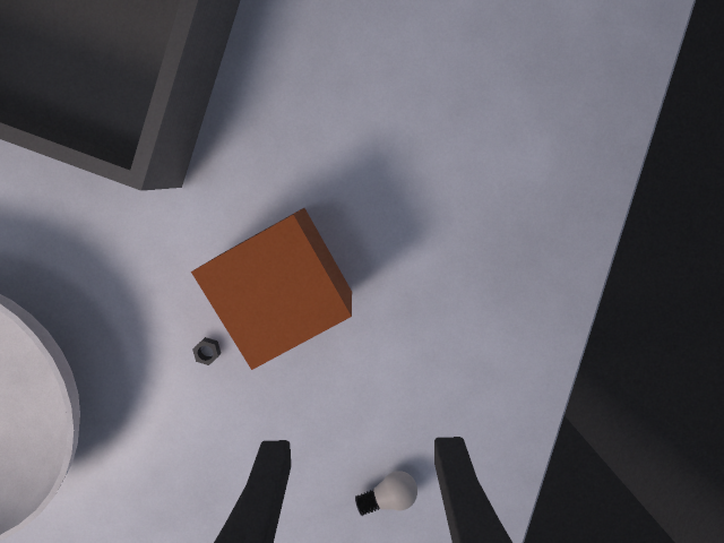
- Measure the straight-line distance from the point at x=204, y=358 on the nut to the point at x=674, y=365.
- About 114.5 centimetres
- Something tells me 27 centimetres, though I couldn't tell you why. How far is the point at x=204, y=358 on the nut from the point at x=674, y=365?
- About 114.5 centimetres
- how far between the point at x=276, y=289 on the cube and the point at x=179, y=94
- About 9.6 centimetres
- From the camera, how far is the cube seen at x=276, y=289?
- About 24.3 centimetres
